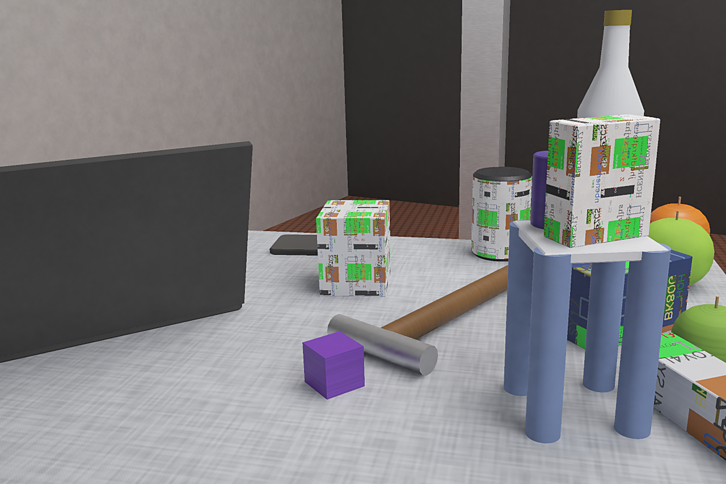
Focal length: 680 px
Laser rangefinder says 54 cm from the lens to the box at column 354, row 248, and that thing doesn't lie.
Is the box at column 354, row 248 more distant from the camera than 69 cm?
No

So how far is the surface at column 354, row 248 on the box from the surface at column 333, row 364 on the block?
16 cm

